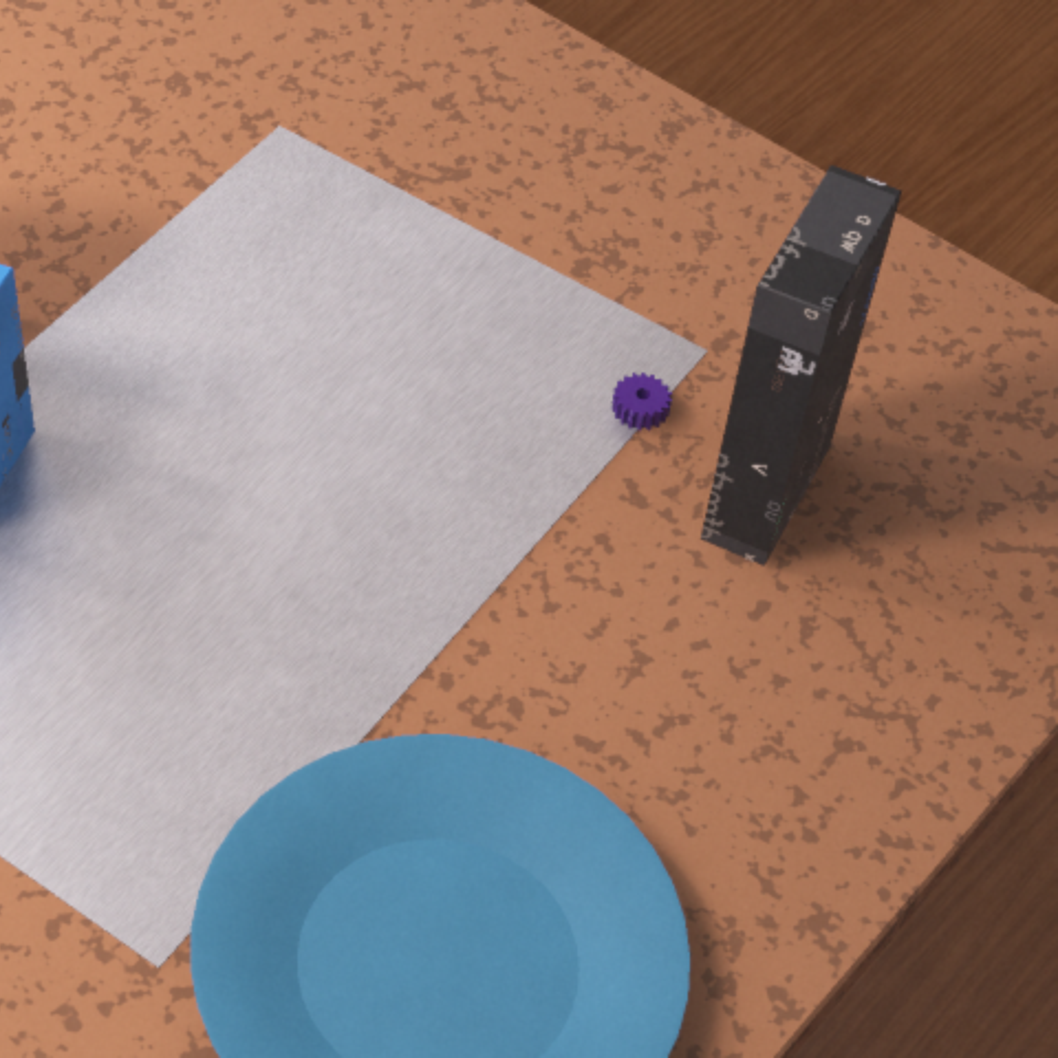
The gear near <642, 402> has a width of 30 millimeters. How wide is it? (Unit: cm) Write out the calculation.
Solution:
True span = 3.0 cm (your figure)
So the width is 3.0 cm.
